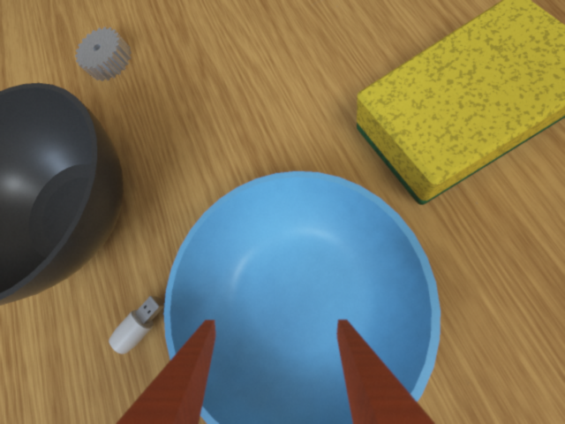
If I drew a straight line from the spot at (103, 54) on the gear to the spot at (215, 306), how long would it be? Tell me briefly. roughly 197 mm
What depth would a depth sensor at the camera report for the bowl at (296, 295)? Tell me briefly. Somewhere near 151 mm.
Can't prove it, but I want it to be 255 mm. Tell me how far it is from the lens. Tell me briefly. About 151 mm.
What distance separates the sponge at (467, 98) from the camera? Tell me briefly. Depth: 132 mm.
